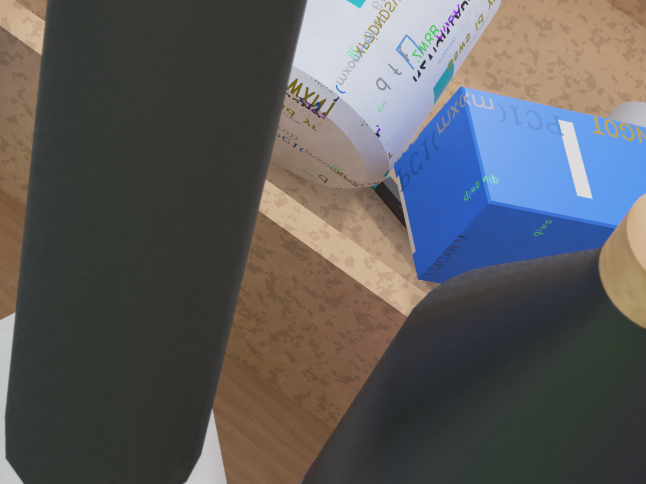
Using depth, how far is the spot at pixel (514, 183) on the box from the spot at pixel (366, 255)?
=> 2.1 inches
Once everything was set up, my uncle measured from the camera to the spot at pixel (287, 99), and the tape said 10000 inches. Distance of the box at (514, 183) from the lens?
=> 34.9 inches
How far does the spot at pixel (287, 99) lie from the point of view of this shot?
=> 10000 inches can't be right. It looks like about 36.5 inches.
